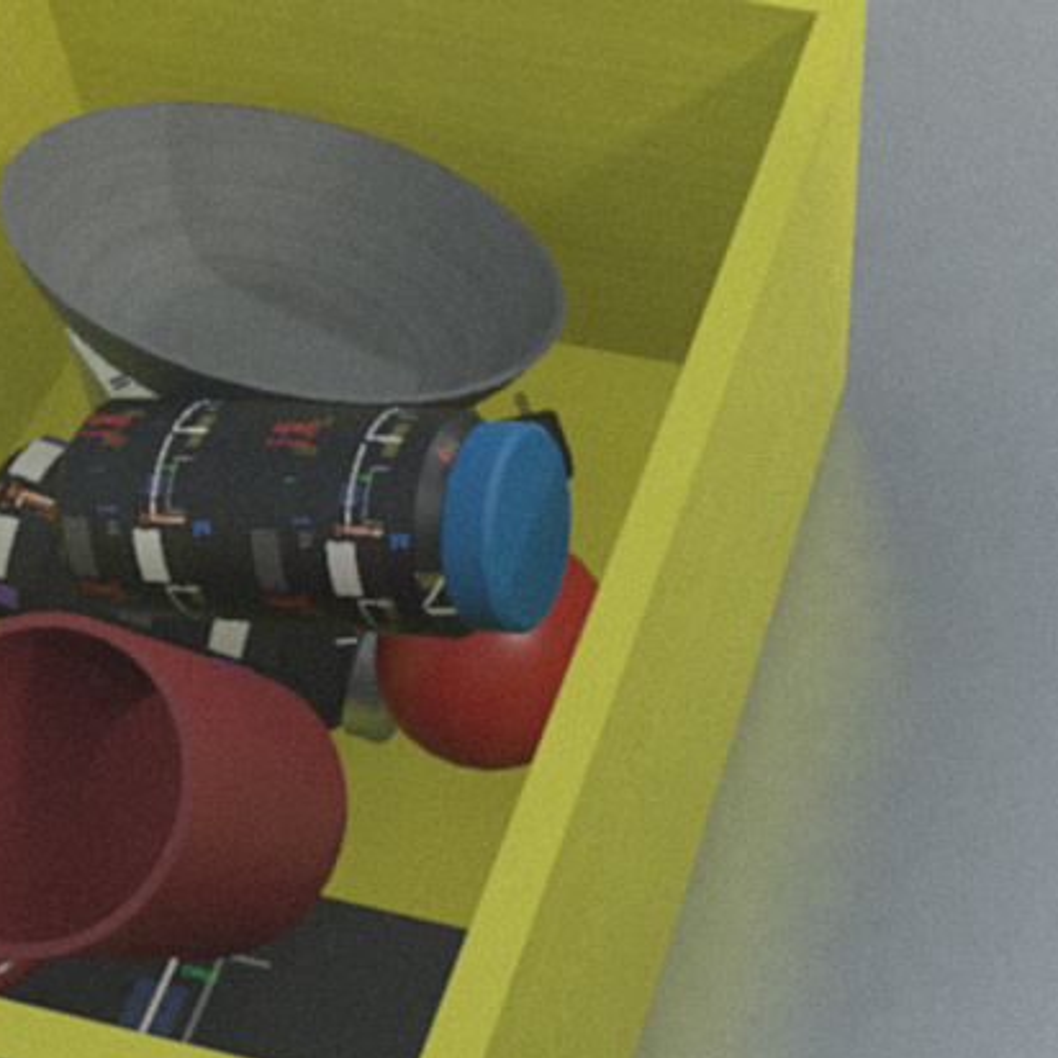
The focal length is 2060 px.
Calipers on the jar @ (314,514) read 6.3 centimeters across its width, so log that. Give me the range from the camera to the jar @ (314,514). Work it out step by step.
Real size ≈ 6.3 cm (given)
Endpoints: (307, 624), (316, 404)
Size in pixels = √((316 - 307)² + (624 - 404)²) = 220 px
Depth = focal length × real size / size in pixels = 2060 × 6.3 / 220 = 59.0 cm
